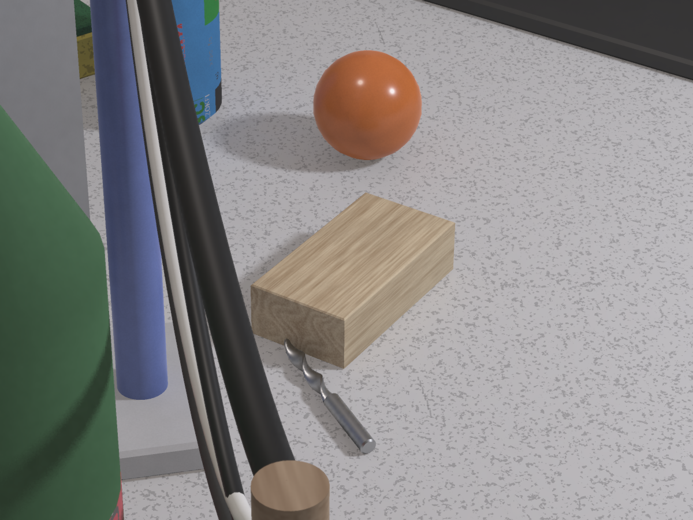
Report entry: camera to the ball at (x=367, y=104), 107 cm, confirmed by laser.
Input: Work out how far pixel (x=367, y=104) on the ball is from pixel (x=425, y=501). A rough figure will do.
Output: 28 cm
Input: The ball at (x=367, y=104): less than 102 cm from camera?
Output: nope
